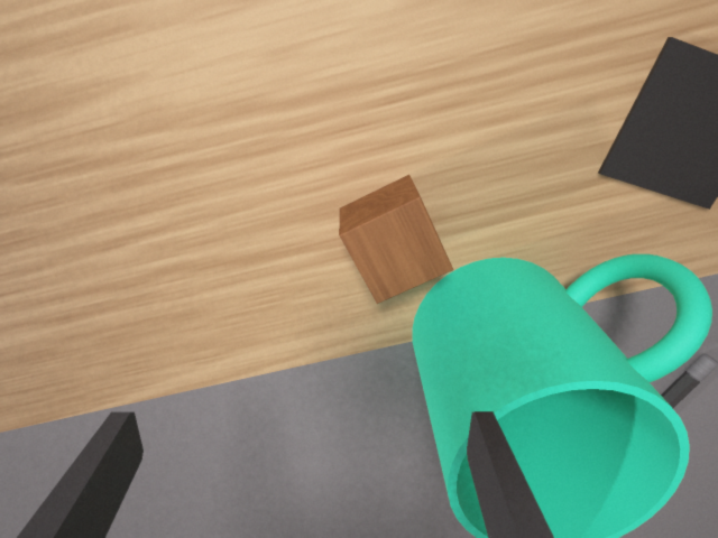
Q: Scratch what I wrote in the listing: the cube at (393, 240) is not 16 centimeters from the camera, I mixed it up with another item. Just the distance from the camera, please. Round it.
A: 19 centimeters
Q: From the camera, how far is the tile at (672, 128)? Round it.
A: 20 centimeters
